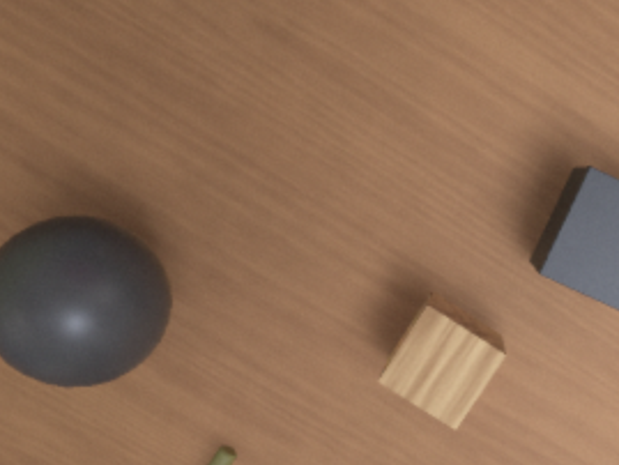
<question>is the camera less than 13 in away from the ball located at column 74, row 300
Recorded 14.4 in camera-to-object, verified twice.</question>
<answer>no</answer>
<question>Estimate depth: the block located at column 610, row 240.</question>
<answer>The depth is 13.1 in.</answer>
